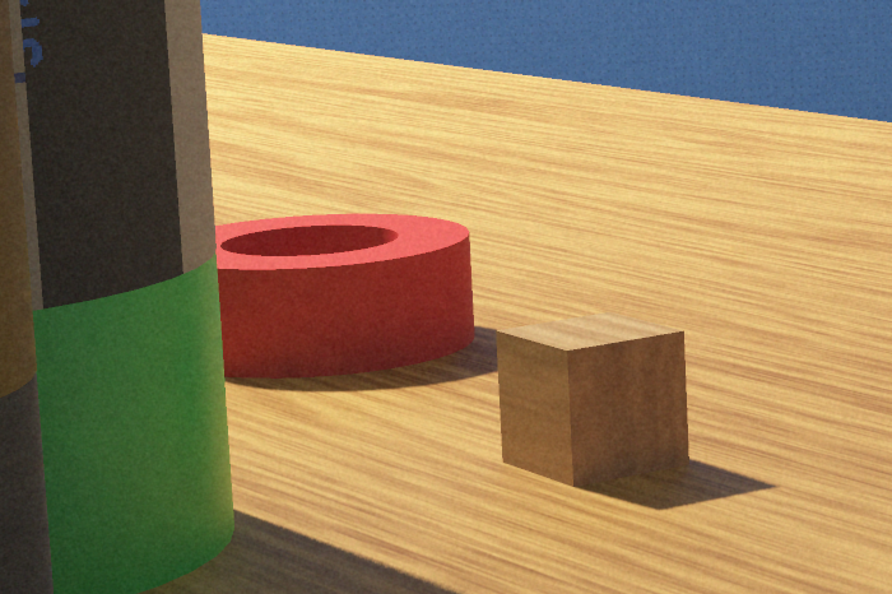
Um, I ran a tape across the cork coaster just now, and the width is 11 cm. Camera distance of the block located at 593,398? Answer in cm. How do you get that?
Actual span ≈ 2.8 cm
Endpoints: (499, 404), (686, 394)
Span in pixels = sqrt((686 - 499)^2 + (404 - 394)^2) = 187 px
Focal length ≈ 3240 px
Distance from the camera = focal length * actual span / span in pixels = 3240 * 2.8 / 187 = 48.5 cm
